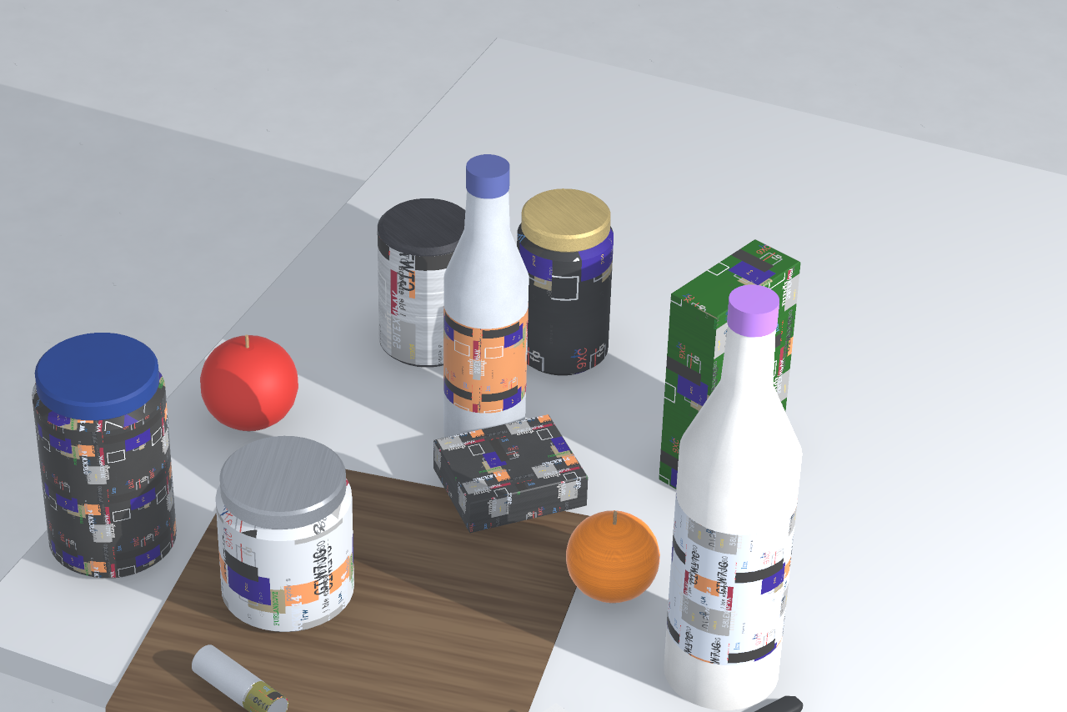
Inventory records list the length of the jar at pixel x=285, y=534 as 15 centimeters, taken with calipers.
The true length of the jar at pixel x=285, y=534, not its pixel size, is 15 centimeters.
